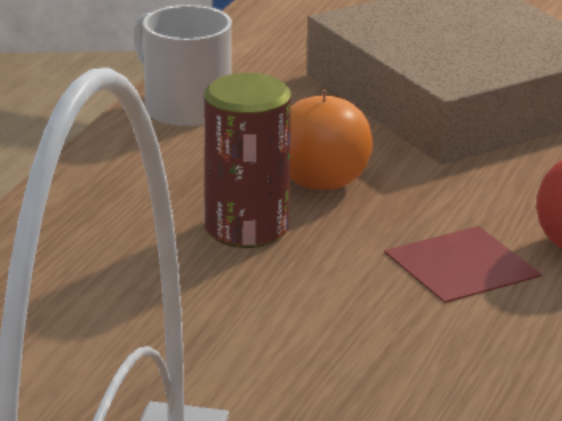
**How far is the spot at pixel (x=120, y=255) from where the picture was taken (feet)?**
5.2 ft

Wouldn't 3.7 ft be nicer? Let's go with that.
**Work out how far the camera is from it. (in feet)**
5.2 ft

